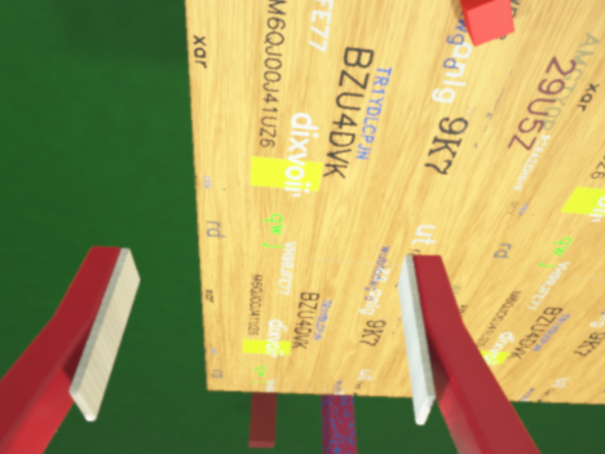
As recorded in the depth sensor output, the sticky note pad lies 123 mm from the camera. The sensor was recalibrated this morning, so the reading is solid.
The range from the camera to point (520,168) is 402 mm.
